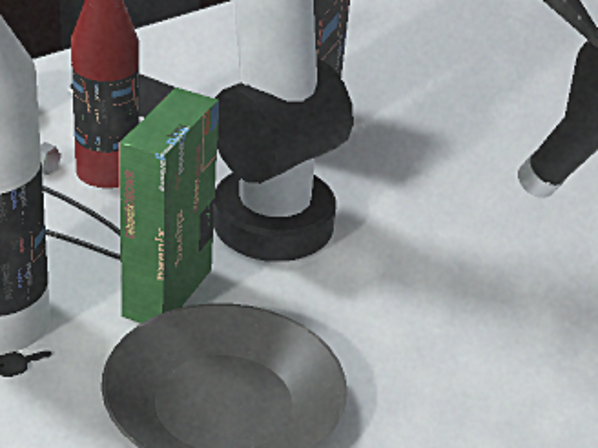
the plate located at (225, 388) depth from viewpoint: 40.1 inches
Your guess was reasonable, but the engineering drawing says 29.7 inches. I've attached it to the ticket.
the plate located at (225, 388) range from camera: 29.7 inches
